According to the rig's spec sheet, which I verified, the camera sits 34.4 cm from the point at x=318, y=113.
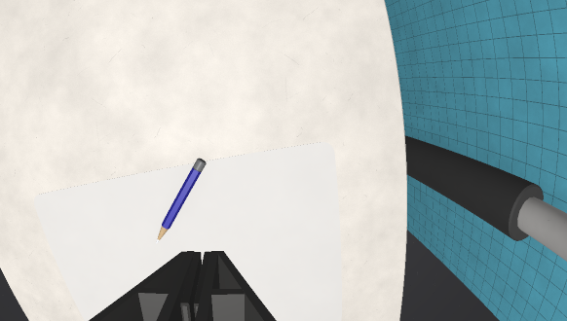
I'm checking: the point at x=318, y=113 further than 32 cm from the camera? Yes.
